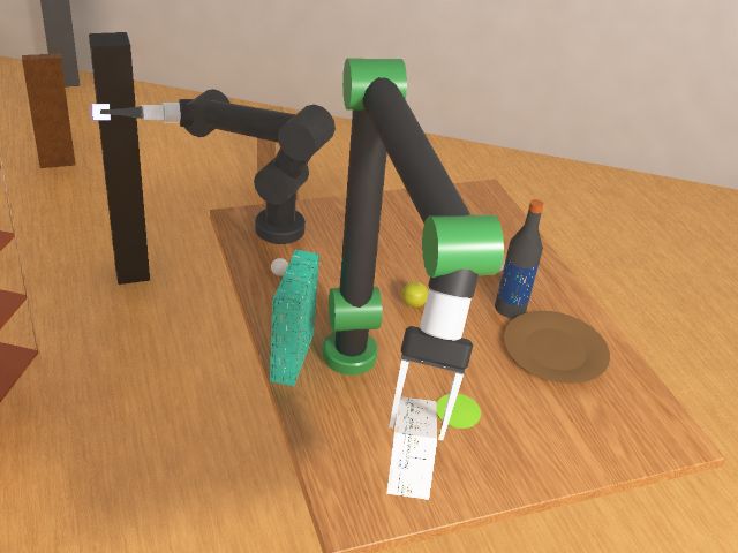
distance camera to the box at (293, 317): 1.66 metres
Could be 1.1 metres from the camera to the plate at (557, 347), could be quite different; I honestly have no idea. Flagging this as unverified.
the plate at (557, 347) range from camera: 1.94 metres
